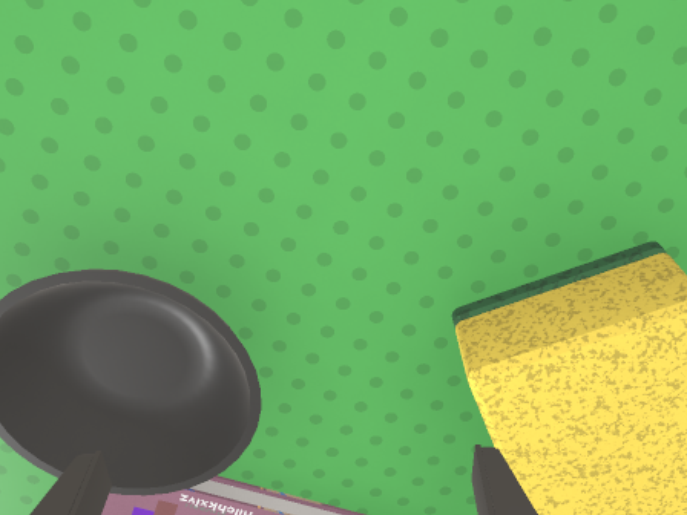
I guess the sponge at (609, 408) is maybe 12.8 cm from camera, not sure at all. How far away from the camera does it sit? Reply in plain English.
17.3 cm.

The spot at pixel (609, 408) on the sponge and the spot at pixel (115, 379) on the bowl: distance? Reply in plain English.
14 cm

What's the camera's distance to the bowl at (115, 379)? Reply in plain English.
20.4 cm from the camera.

